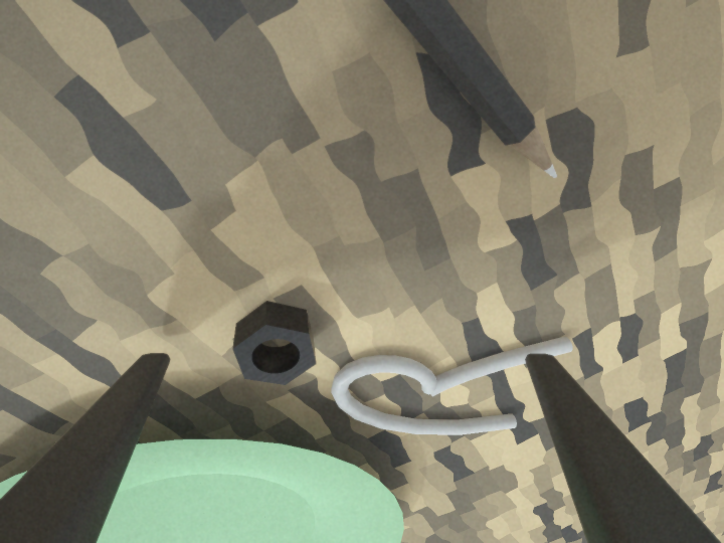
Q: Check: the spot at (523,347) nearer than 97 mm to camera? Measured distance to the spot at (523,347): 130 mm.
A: No
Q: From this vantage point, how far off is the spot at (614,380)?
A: 152 mm
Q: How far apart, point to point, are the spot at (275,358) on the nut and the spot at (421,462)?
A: 88 mm
